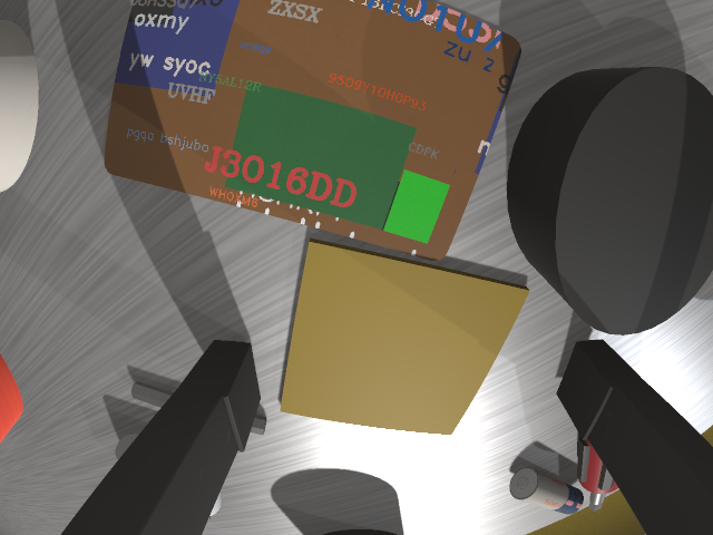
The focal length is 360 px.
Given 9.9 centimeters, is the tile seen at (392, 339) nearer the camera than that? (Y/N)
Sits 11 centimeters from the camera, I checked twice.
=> N
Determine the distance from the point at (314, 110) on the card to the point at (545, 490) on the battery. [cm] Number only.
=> 18.9
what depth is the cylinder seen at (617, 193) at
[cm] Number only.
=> 6.4
